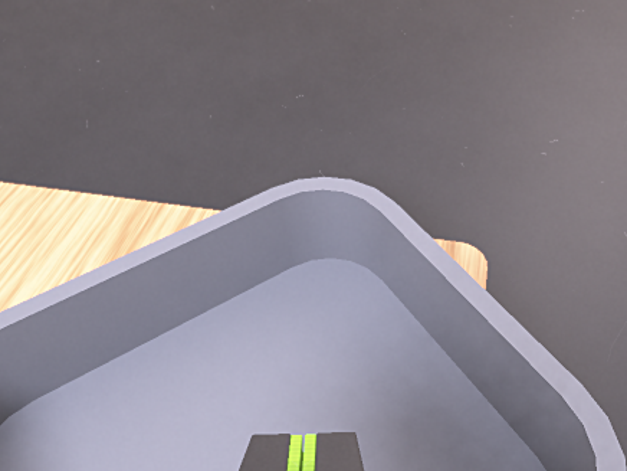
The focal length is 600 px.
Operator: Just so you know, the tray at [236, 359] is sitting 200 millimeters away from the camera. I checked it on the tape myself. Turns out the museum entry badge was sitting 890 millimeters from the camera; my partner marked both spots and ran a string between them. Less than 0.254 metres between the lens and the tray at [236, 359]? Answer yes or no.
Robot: Yes
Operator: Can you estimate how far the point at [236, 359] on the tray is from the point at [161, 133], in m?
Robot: 0.136 metres
